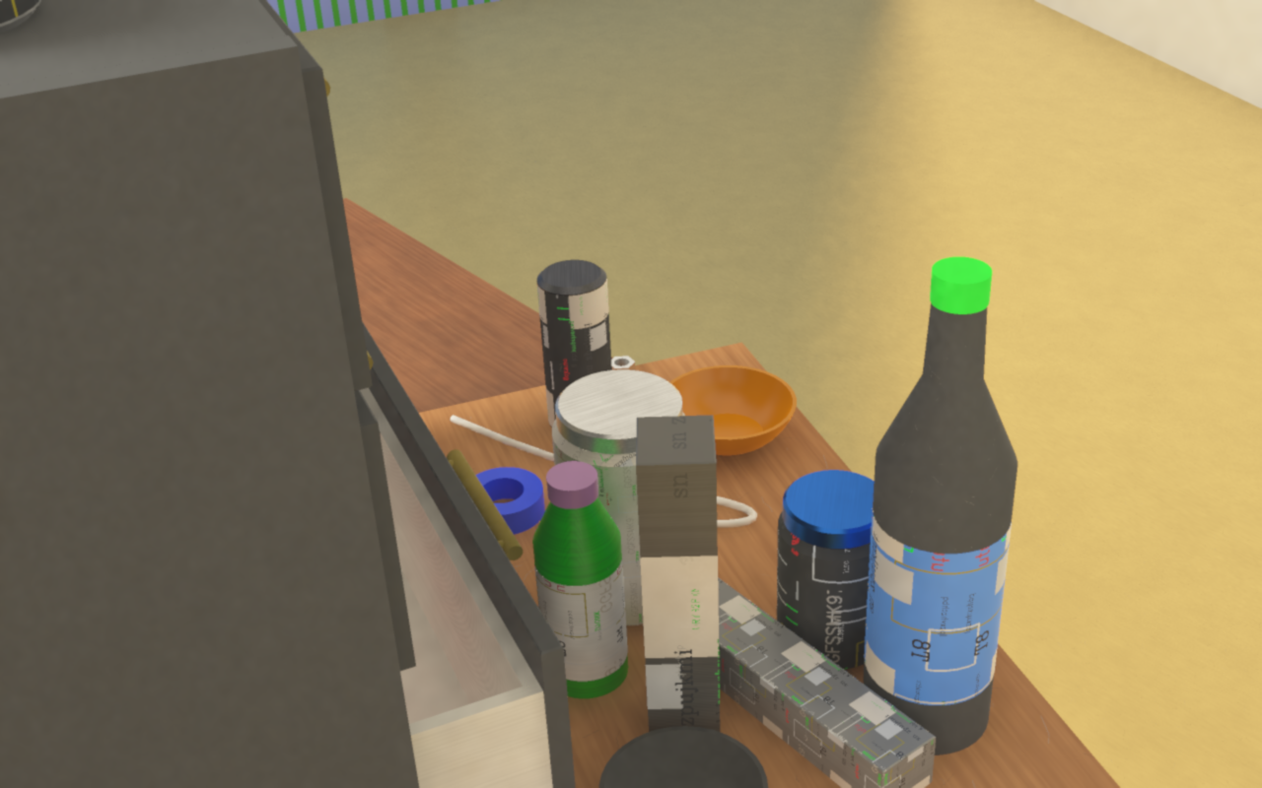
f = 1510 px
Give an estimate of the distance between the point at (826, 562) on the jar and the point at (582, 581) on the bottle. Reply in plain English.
I get 14.6 cm.
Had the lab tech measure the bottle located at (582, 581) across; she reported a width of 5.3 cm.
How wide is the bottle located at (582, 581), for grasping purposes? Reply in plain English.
From what you told me, 5.3 cm.
